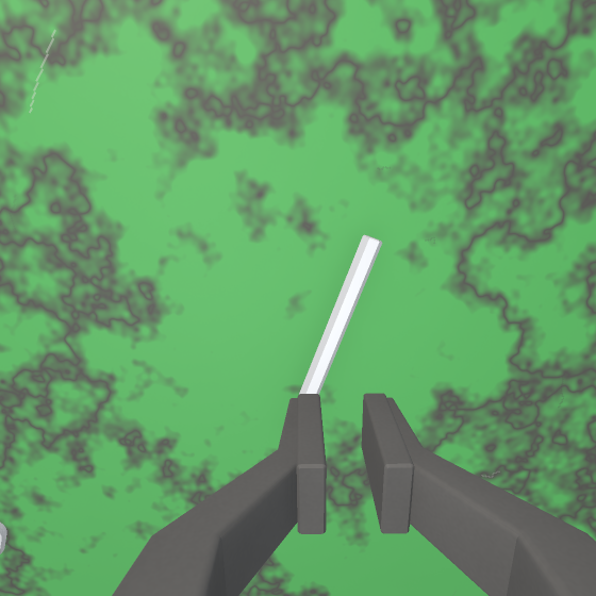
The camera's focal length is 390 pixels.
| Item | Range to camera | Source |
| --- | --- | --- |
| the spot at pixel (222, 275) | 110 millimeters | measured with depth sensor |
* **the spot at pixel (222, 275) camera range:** 110 millimeters
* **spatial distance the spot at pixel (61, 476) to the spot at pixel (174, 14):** 139 millimeters
